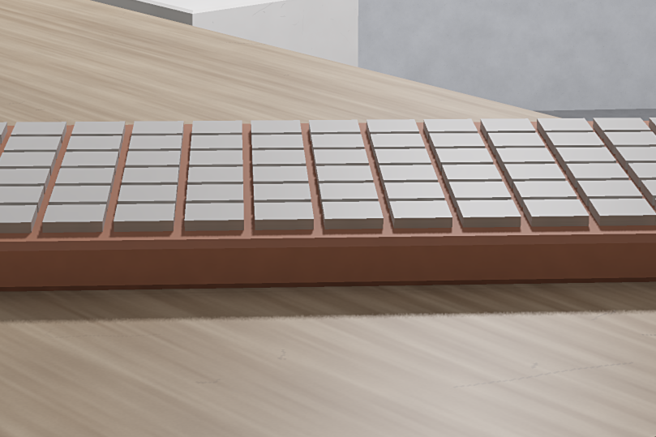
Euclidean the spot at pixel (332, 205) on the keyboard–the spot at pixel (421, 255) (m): 0.033
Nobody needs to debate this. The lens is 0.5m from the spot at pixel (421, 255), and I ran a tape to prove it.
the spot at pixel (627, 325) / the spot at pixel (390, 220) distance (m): 0.077
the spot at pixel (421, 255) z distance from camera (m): 0.5
